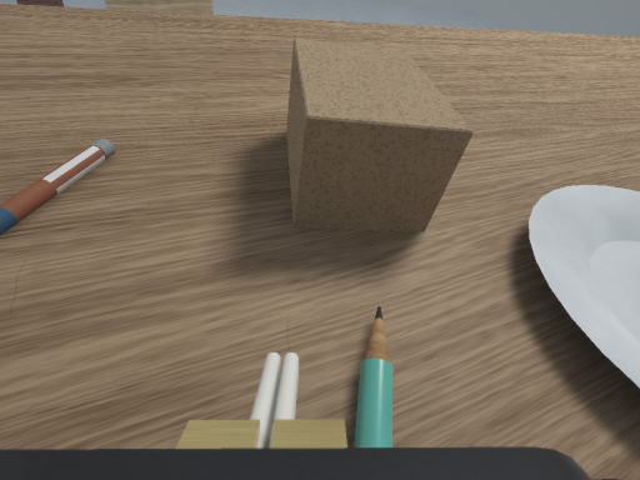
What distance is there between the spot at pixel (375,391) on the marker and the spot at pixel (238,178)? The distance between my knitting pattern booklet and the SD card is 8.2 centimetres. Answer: approximately 14.3 centimetres
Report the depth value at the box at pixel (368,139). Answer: approximately 14.7 centimetres
